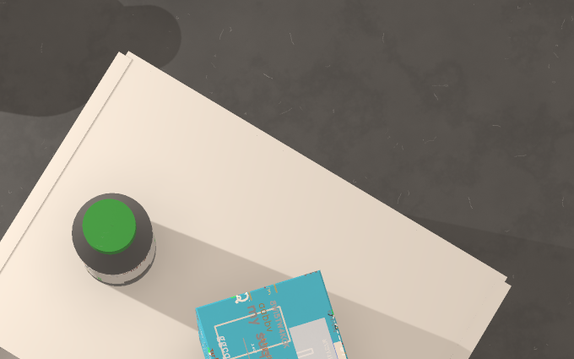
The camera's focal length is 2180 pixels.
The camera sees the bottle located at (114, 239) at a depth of 122.1 cm.
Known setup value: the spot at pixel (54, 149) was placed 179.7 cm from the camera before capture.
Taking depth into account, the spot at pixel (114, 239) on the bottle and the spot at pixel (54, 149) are 56.5 cm apart.
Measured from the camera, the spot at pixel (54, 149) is 179.7 cm away.
